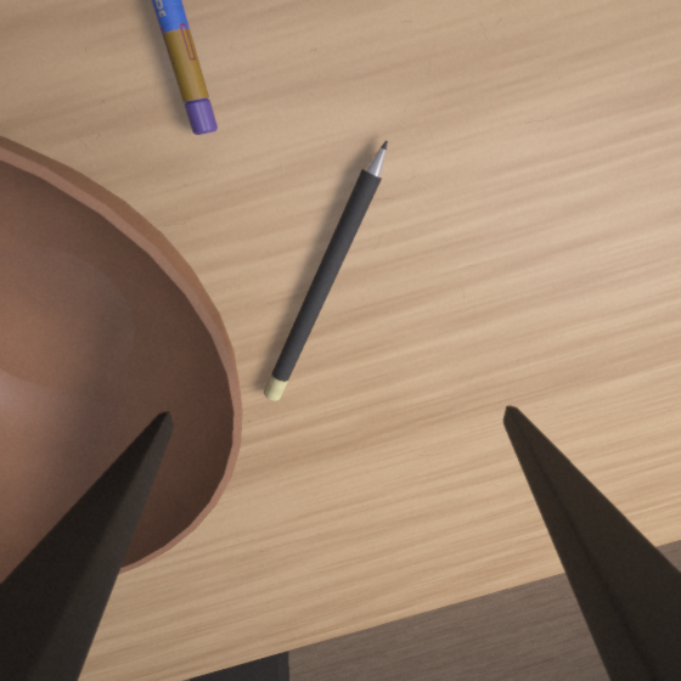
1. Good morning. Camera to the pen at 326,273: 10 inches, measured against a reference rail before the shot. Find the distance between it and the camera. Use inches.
The camera is 10 inches from the pen at 326,273.
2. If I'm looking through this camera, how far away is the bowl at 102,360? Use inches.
It's 10.6 inches away.
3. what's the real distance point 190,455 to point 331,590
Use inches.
9.7 inches
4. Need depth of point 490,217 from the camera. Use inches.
10.4 inches.
